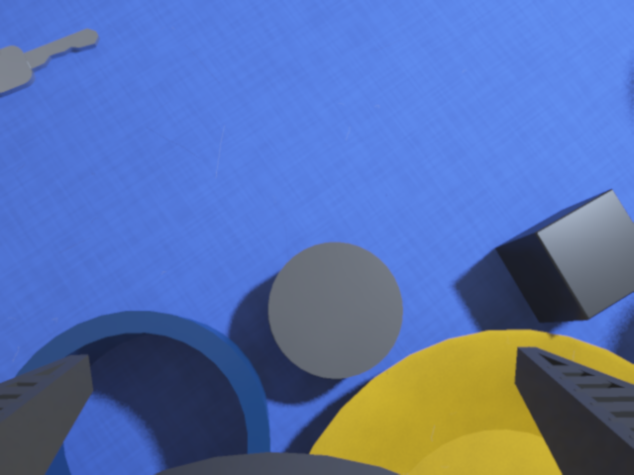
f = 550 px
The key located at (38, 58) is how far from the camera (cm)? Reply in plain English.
The key located at (38, 58) has a depth from the camera of 25 cm.
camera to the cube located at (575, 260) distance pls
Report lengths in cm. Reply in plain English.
The camera depth at the cube located at (575, 260) is 22 cm.
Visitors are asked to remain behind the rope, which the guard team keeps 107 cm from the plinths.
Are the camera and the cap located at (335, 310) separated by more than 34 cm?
nope
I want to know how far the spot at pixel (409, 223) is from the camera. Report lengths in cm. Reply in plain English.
The camera is separated from the spot at pixel (409, 223) by 25 cm.
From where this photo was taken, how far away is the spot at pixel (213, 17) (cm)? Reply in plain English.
Relative to the camera, the spot at pixel (213, 17) sits at a depth of 26 cm.
